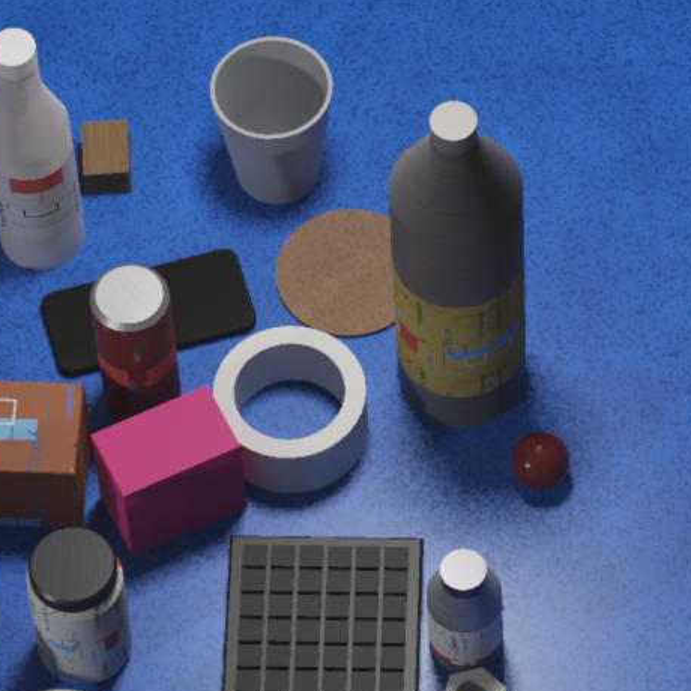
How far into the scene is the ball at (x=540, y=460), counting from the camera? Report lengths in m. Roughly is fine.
About 3.6 m
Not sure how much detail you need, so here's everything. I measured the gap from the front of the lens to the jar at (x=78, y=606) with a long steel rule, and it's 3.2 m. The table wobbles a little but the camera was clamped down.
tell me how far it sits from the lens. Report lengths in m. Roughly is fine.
3.2 m
